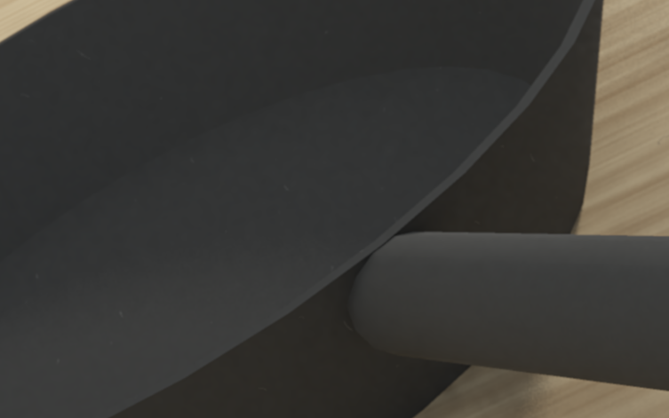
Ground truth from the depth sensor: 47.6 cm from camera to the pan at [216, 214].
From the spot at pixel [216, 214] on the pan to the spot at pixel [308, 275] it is 5 cm.
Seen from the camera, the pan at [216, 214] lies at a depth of 47.6 cm.
